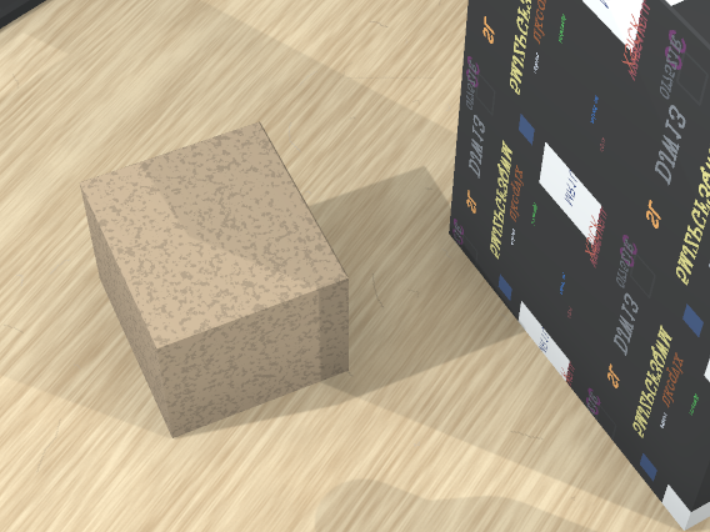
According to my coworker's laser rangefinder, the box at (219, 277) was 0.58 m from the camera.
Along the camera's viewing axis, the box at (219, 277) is 0.58 m out.
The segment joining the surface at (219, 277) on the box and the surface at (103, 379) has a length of 0.081 m.
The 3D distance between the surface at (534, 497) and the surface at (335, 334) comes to 0.097 m.
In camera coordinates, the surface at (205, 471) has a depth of 0.604 m.
